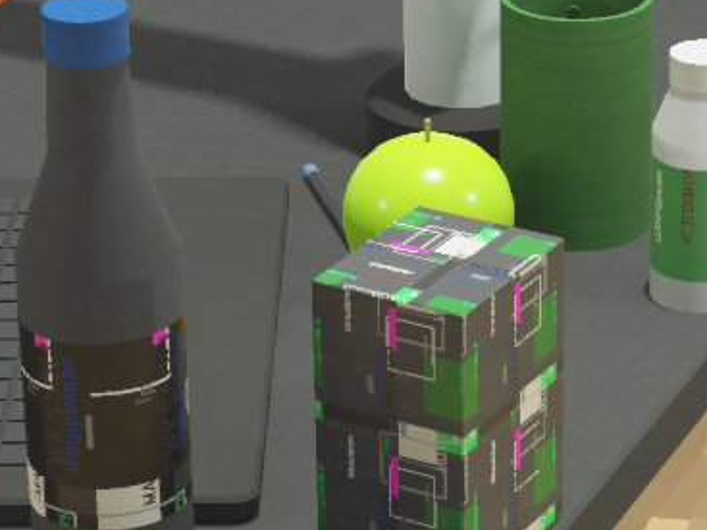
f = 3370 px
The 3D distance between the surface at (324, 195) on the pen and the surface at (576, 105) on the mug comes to 0.144 m.
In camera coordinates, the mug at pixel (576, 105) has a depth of 1.511 m.
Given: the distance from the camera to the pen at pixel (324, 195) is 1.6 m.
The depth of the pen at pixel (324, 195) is 1.6 m.
